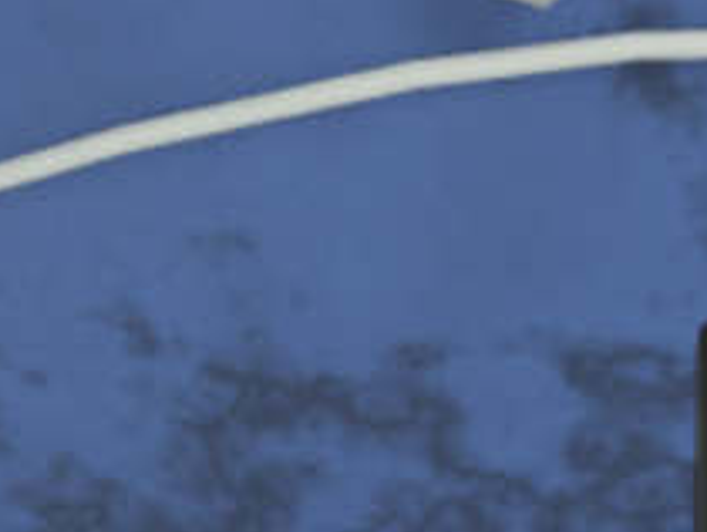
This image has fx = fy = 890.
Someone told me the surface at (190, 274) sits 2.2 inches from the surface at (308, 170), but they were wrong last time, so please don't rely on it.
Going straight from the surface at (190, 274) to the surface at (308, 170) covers 1.7 inches.
